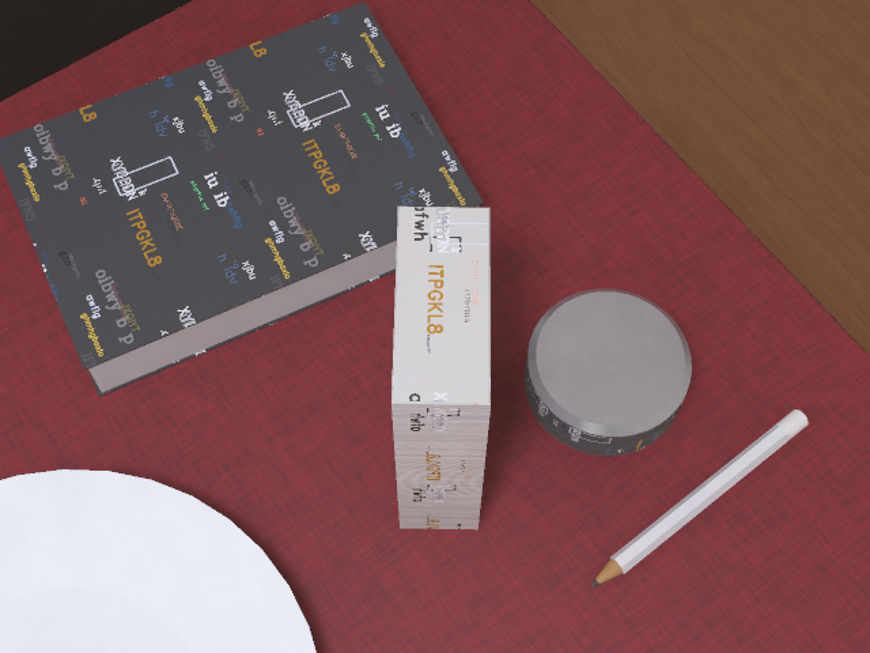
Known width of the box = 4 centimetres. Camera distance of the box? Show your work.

Real span ≈ 4.0 cm, as given
Edges: (393, 367), (490, 367)
Apparent span = 490 - 393 = 97 px
Focal length ≈ 1310 px
Distance from the camera = focal length × real span / apparent span = 1310 × 4.0 / 97 = 54.0 cm
